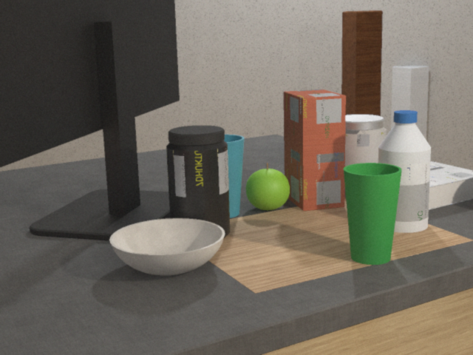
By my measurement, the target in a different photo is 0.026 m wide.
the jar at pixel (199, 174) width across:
0.075 m
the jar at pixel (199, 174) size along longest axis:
0.122 m
